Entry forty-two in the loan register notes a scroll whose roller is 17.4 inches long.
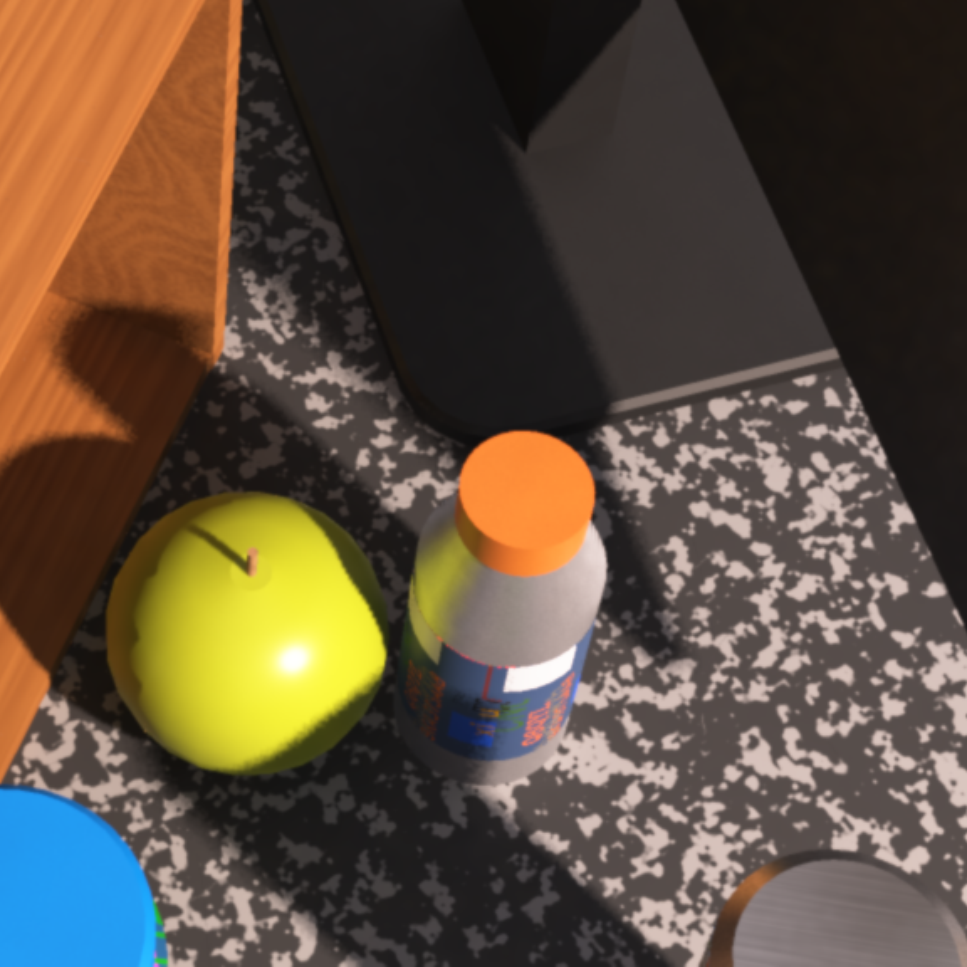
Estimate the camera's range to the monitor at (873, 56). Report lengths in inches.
around 28.9 inches

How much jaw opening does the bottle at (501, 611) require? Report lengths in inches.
around 1.7 inches

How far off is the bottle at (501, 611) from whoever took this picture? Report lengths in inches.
around 30.1 inches

